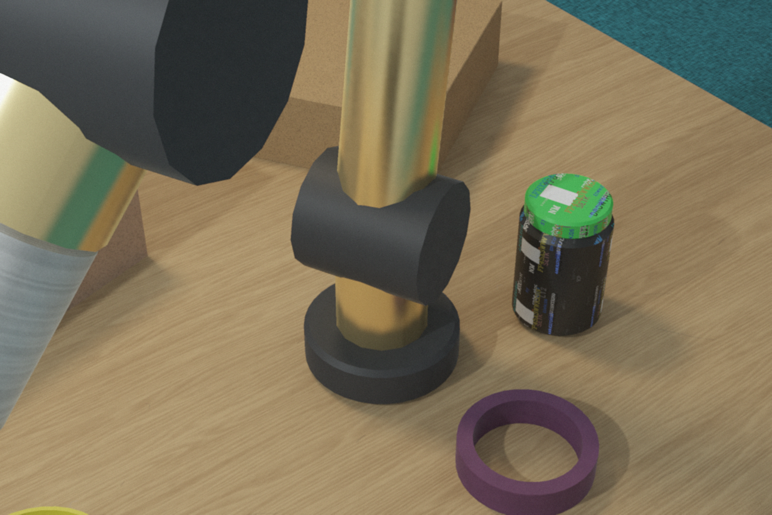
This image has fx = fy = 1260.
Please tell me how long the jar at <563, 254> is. about 12.6 centimetres
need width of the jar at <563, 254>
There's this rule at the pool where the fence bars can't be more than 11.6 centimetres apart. about 6.9 centimetres
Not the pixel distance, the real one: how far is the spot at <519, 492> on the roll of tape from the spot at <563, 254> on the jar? about 18.8 centimetres
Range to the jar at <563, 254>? about 92.8 centimetres
